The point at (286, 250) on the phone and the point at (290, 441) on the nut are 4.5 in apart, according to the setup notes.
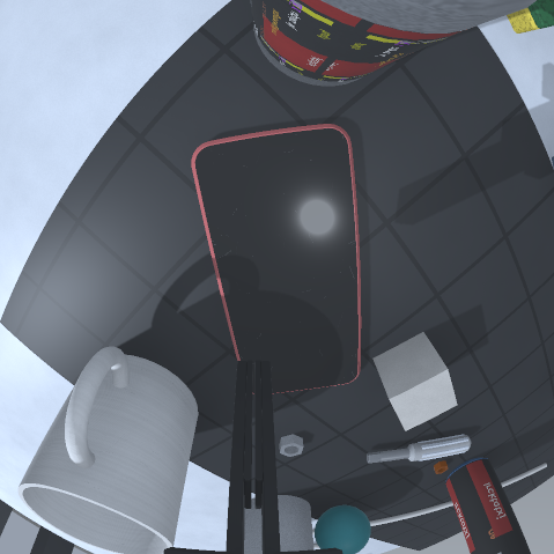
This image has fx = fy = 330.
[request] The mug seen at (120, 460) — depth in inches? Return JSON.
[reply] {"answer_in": 3.9}
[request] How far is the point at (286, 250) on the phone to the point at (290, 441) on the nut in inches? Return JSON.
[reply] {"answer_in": 4.5}
